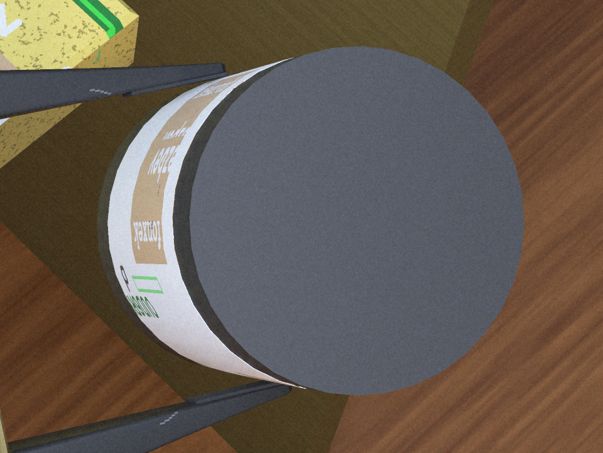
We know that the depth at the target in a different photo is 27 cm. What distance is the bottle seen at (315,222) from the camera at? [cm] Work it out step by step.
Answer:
True size ≈ 6.6 cm
Endpoints: (269, 64), (356, 395)
Size in the image = √((356 − 269)² + (395 − 64)²) = 342 px
Focal length ≈ 2440 px
Distance = focal length × true size ÷ size in the image = 2440 × 6.6 ÷ 342 = 47.1 cm
